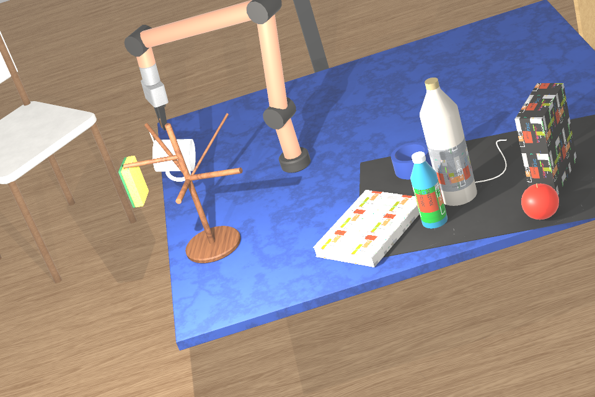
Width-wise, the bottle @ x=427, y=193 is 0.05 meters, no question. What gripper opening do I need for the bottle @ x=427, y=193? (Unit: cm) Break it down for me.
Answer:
Physical size = 5.0 cm (your figure)
Answer: 5.0 cm
